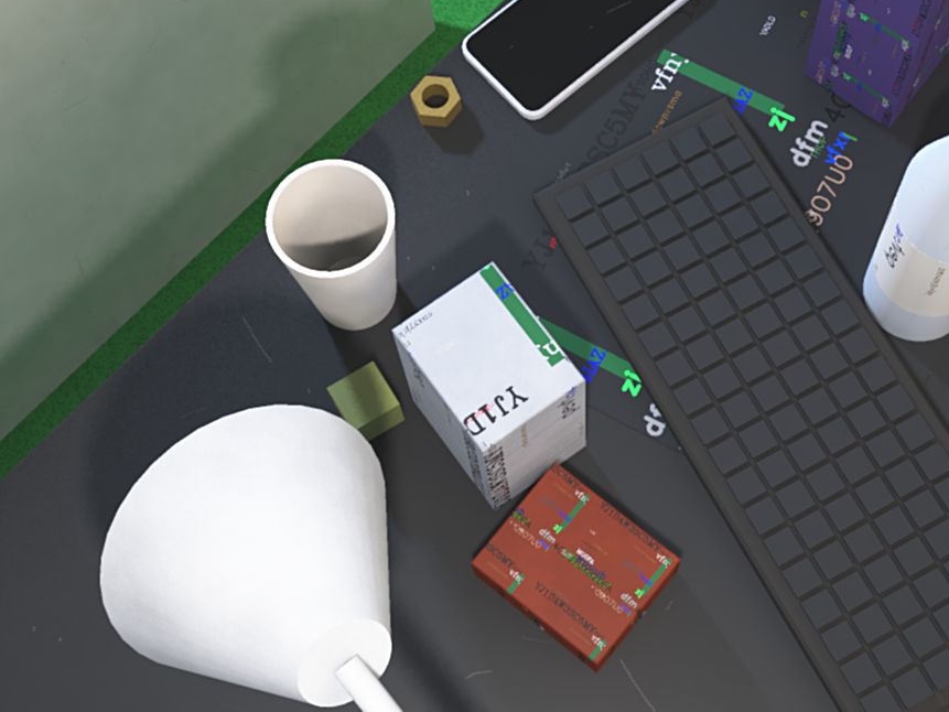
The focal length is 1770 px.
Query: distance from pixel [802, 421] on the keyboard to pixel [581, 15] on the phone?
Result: 283 mm
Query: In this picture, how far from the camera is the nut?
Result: 1048 mm
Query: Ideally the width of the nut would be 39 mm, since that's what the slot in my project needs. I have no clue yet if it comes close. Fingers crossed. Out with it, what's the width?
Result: 27 mm
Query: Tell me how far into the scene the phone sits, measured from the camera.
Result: 1063 mm
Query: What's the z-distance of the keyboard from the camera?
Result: 961 mm
